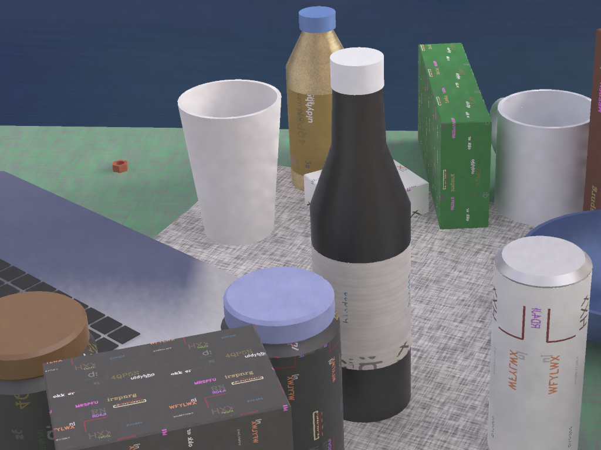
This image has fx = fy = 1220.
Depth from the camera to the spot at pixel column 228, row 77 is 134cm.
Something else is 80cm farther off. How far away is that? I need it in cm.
214cm

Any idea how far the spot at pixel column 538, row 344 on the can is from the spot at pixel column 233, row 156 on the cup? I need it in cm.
Approximately 34cm

